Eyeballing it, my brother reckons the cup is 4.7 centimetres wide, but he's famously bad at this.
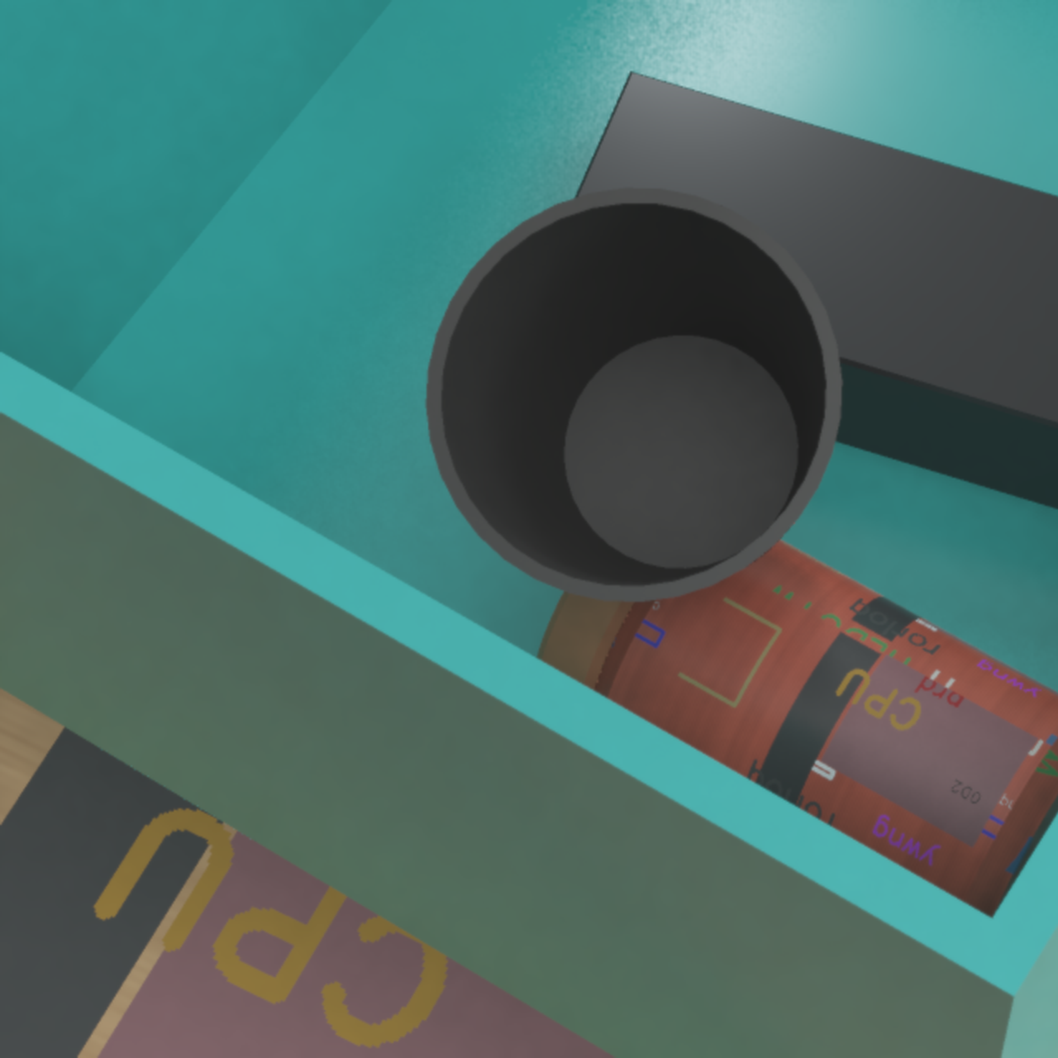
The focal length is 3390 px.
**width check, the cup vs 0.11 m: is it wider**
no

